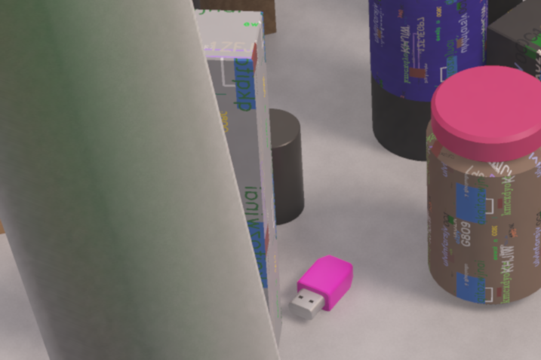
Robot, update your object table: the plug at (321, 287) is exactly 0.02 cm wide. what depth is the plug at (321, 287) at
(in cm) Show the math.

0.02 cm can't be right, so I'll go by the picture.
Physical span ≈ 2.1 cm
Edge pixels: (304, 273), (337, 302)
Span in pixels = √((337 - 304)² + (302 - 273)²) = 44 px
Focal length ≈ 2550 px
Distance = focal length × physical span / span in pixels = 2550 × 2.1 / 44 = 121.7 cm
